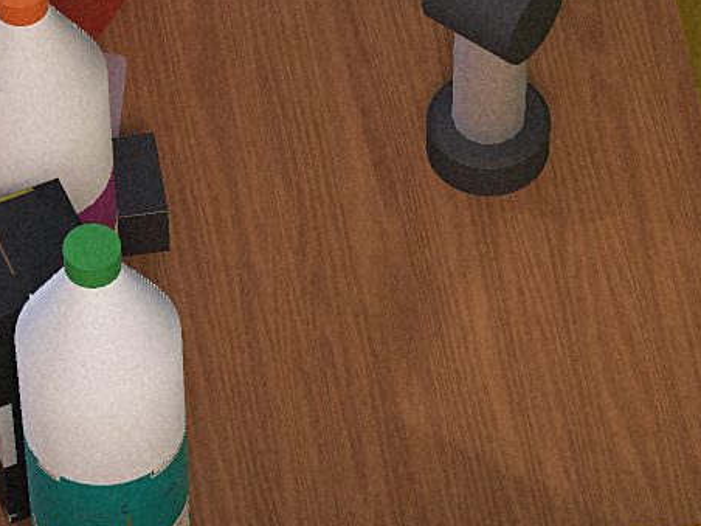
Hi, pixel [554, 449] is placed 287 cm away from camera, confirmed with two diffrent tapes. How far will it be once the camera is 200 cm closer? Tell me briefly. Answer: That comes to 87 cm.
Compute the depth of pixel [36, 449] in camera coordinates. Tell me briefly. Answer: 267 cm.
